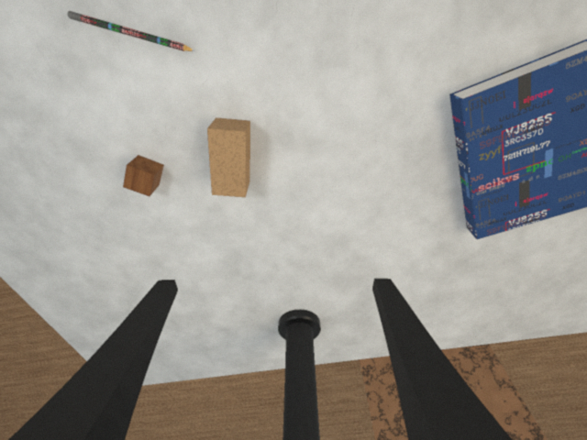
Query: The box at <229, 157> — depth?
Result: around 38.2 cm
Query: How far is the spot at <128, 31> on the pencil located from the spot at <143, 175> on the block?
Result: around 17 cm
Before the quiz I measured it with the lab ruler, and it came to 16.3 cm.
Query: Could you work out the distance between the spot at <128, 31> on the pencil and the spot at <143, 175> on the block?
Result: 16.3 cm
